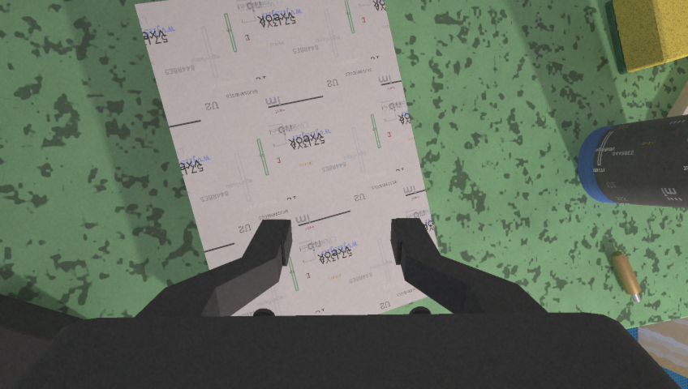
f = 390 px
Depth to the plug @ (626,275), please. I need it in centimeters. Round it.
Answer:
33
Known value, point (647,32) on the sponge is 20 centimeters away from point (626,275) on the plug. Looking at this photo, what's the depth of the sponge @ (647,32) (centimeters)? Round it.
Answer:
31
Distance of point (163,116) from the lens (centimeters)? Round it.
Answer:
25
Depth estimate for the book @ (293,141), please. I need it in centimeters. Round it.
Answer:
24
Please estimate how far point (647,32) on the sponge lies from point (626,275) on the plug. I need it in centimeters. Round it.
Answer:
20
